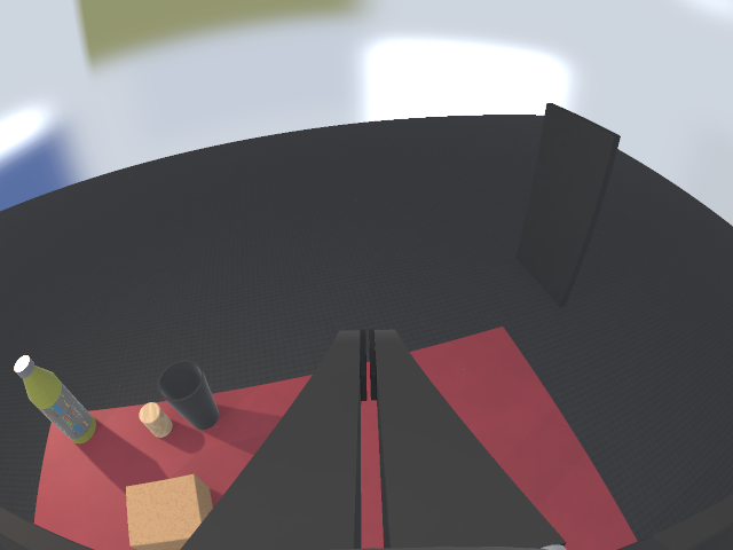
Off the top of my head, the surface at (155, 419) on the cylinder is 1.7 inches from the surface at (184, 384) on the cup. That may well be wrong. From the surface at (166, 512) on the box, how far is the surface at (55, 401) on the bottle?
9.1 inches

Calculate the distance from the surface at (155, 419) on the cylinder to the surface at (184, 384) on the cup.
2.7 inches

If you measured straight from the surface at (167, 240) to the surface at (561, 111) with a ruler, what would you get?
104.1 inches

